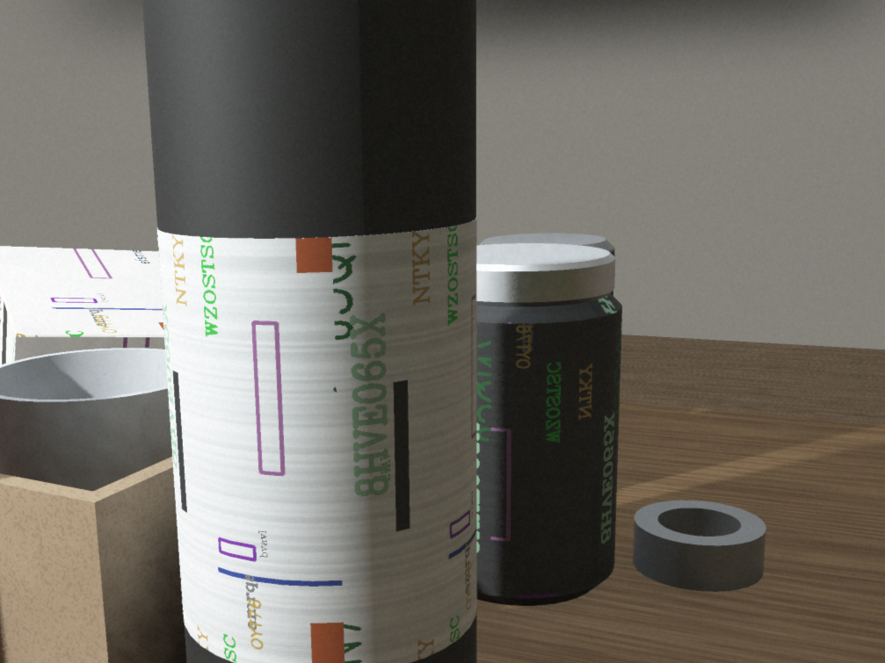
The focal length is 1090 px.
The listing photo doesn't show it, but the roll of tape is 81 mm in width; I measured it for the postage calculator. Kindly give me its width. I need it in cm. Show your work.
Real span = 8.1 cm (your figure)
There's nothing to calculate: the width is 8.1 cm.
